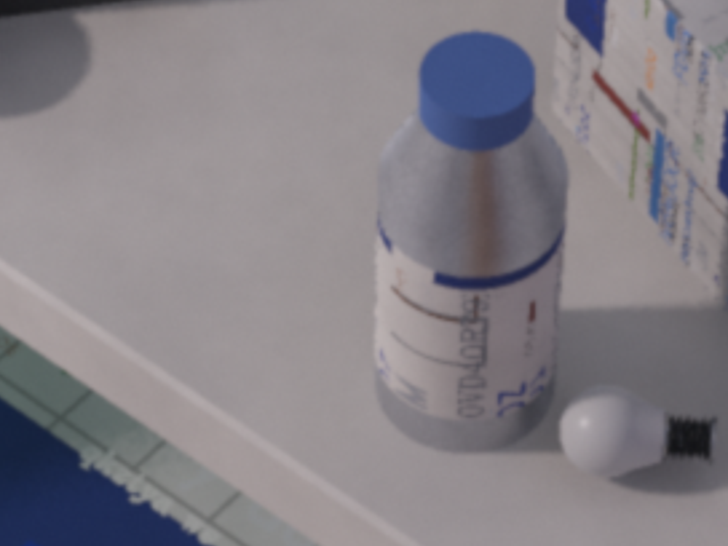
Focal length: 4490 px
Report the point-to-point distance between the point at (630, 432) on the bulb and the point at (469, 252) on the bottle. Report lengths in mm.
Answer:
around 79 mm
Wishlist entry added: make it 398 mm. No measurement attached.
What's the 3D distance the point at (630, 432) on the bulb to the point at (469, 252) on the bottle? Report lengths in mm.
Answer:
around 79 mm
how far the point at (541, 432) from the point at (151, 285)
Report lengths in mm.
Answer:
around 121 mm
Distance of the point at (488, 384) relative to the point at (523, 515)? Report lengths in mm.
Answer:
around 39 mm
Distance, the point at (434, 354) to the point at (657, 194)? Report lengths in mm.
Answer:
around 106 mm
